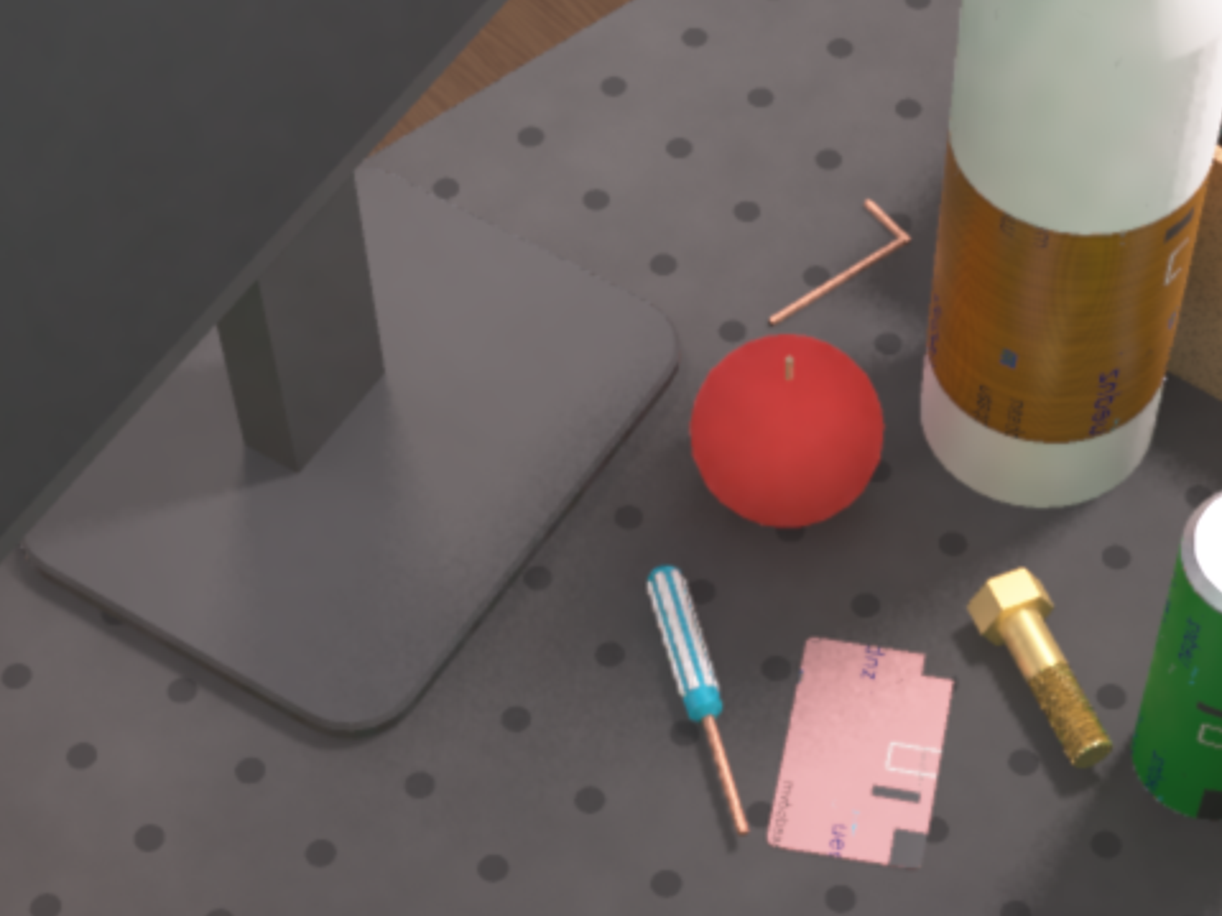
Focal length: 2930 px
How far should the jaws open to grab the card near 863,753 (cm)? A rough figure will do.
about 5 cm

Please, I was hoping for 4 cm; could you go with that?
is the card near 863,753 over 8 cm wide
no

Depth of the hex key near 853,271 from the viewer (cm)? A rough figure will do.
about 113 cm

